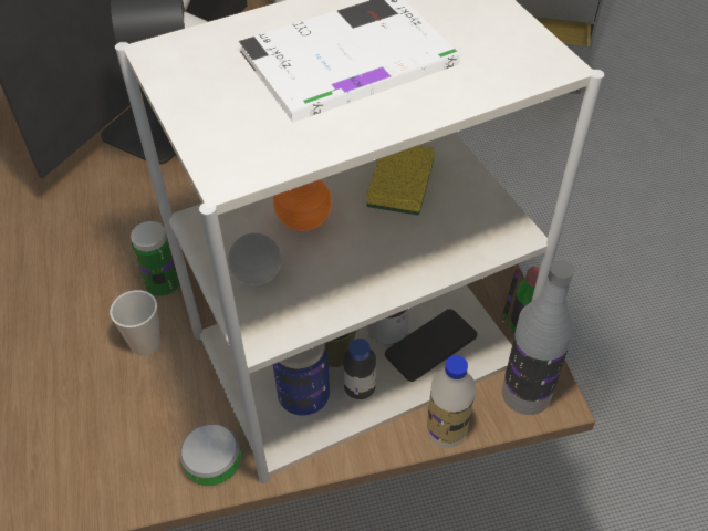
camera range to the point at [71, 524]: 114.4 centimeters.
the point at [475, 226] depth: 111 centimeters.
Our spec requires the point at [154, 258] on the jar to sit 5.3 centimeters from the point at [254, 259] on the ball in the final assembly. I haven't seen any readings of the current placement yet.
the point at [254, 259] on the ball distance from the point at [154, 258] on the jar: 38 centimeters.
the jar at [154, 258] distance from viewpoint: 132.2 centimeters.
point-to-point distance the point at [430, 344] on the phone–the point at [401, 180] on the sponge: 30.5 centimeters.
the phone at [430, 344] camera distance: 130.8 centimeters.
